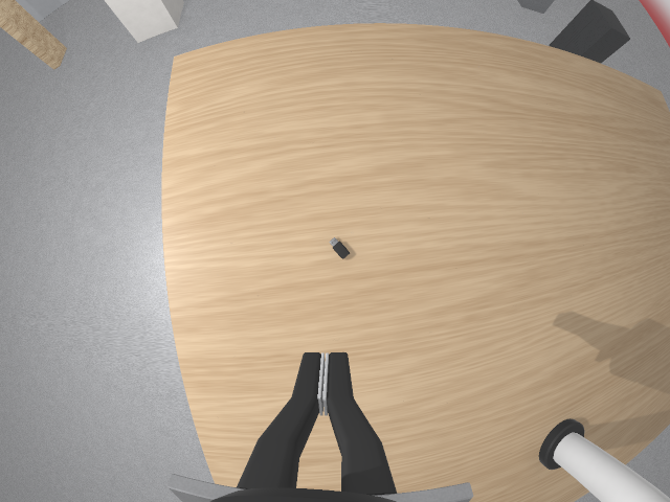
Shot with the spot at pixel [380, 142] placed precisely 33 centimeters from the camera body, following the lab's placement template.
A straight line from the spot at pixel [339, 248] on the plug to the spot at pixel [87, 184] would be 134.7 centimeters long.
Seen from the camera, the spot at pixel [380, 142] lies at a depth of 33 centimeters.
